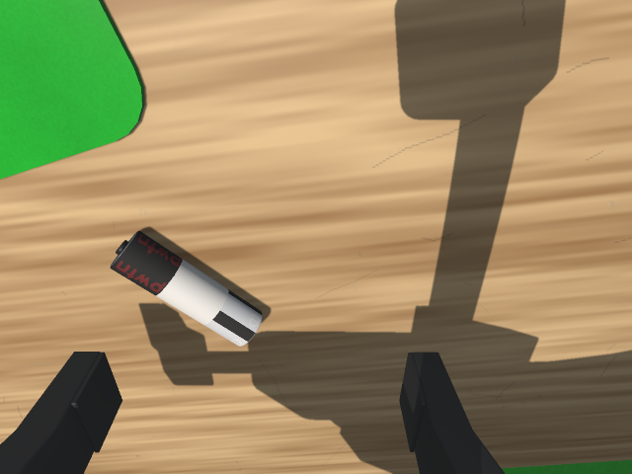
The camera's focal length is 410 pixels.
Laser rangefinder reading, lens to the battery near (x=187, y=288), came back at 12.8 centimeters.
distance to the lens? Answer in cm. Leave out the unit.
12.8
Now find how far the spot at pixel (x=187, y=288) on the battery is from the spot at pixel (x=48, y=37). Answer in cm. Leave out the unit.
7.5
